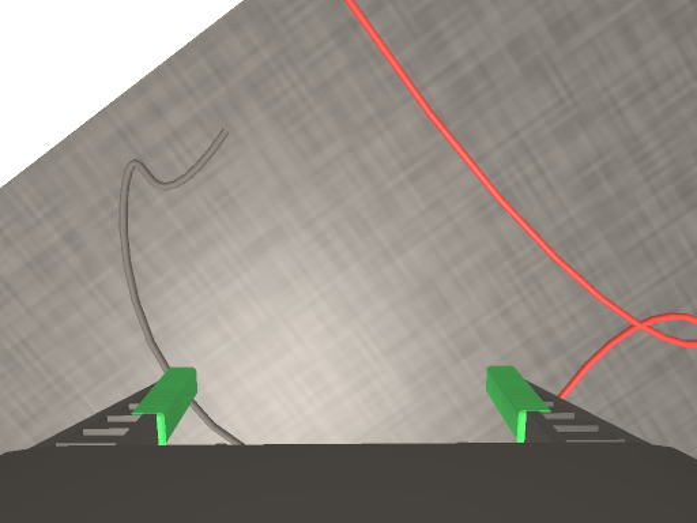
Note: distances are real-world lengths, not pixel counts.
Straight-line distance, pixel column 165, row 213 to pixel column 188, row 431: 11 cm.
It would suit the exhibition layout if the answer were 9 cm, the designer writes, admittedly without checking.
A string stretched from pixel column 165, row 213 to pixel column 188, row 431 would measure 11 cm.
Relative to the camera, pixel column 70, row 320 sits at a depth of 24 cm.
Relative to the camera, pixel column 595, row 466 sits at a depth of 6 cm.
